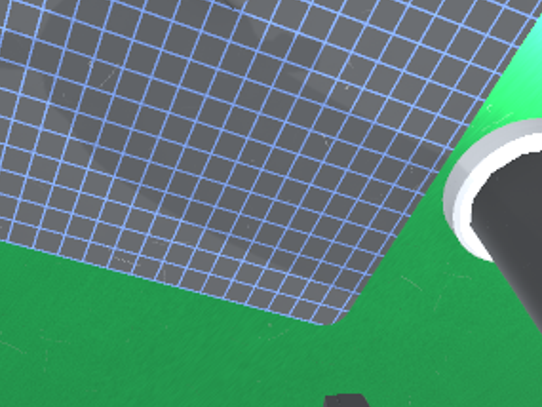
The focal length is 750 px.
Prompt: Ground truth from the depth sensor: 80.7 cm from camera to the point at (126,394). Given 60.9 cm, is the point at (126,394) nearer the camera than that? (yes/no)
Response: No.

